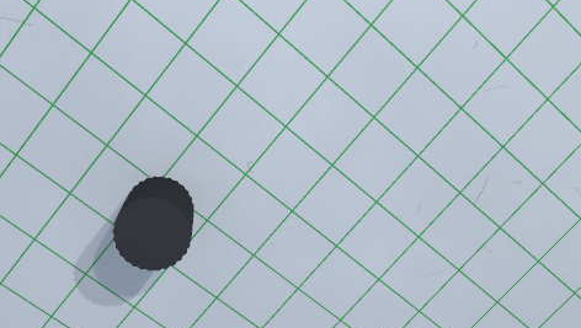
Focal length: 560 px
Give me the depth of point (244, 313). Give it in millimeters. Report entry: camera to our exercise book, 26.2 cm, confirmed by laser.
164 millimetres
